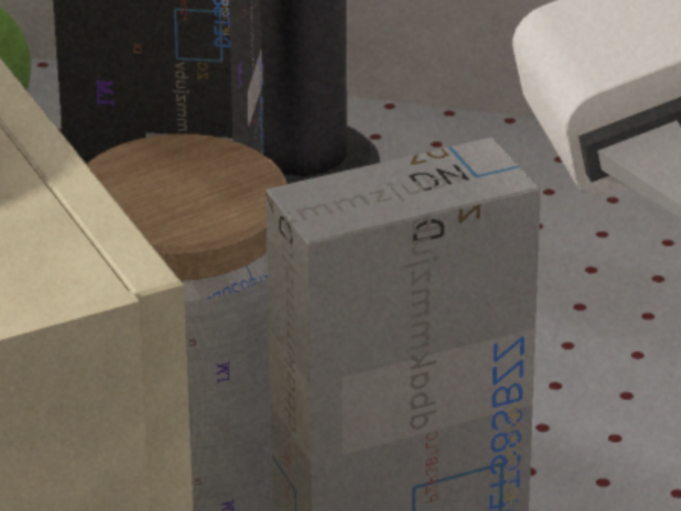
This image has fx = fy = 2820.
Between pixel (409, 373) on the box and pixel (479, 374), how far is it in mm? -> I'd say 28 mm.
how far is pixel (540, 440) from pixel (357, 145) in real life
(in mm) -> It's about 190 mm.
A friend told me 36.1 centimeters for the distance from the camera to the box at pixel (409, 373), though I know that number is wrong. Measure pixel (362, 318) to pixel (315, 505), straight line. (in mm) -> About 76 mm.
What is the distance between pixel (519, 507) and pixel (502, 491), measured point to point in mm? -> Looks like 11 mm.
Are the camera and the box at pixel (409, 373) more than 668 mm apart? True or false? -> true
